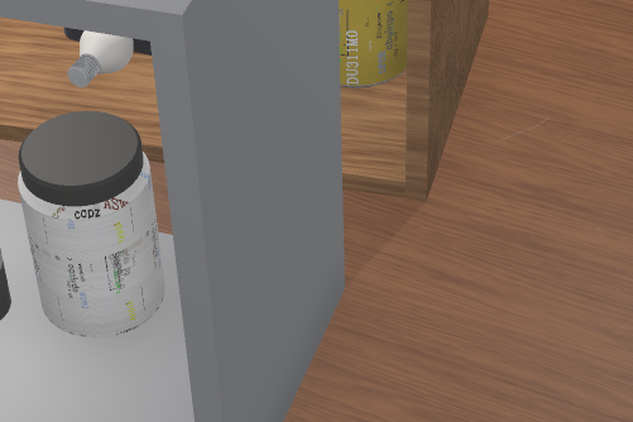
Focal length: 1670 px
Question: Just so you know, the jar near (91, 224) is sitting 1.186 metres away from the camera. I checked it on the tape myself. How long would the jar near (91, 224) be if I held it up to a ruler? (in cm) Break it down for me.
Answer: Distance ≈ 118.6 cm (given)
Edge pixels: (73, 113), (110, 335)
Size in the image = √((110 − 73)² + (335 − 113)²) = 225 px
True size = distance × size in the image / focal length = 118.6 × 225 / 1670 = 16.0 cm
